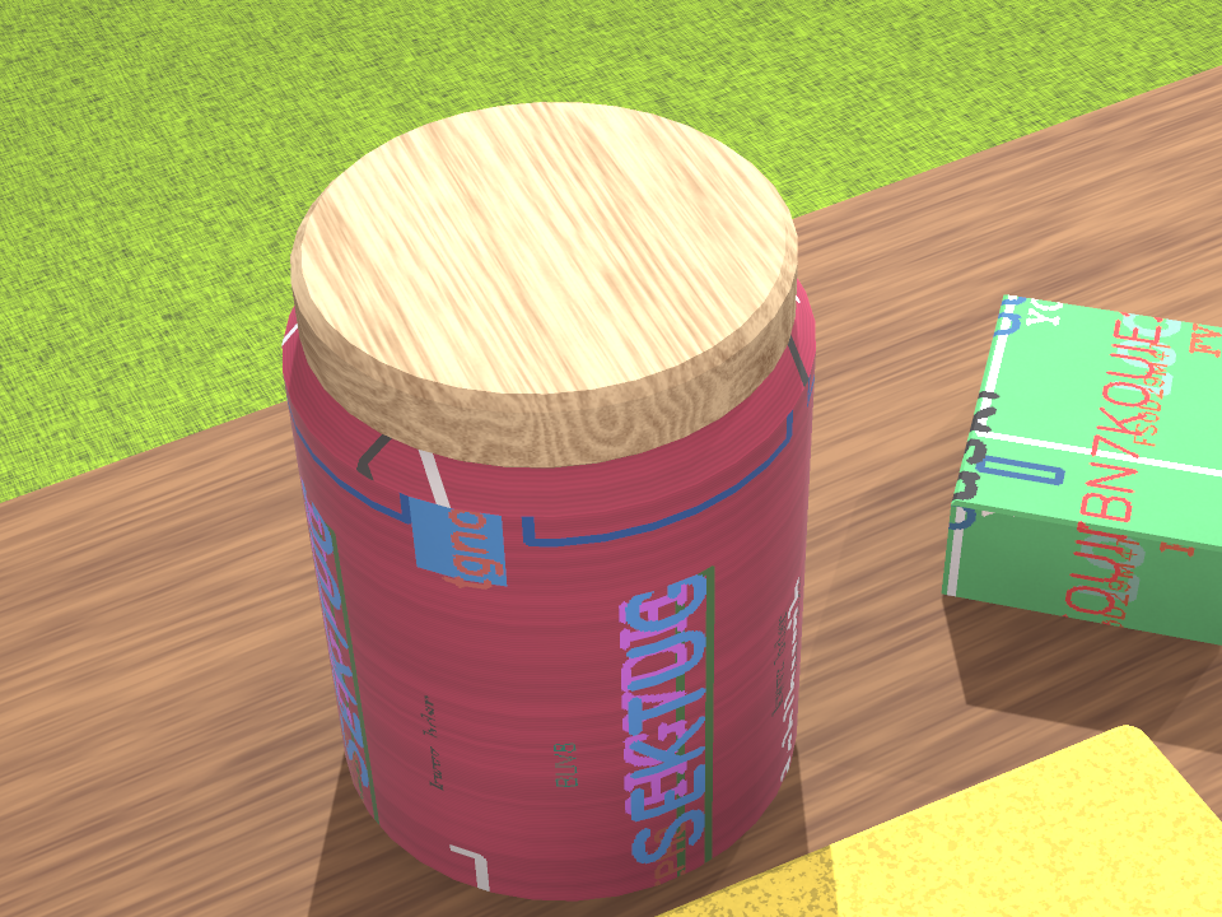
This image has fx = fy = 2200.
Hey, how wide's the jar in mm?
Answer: Roughly 85mm.
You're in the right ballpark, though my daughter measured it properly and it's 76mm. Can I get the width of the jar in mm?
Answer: 76mm.
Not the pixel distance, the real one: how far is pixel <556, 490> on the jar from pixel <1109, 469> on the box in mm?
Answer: Roughly 144mm.
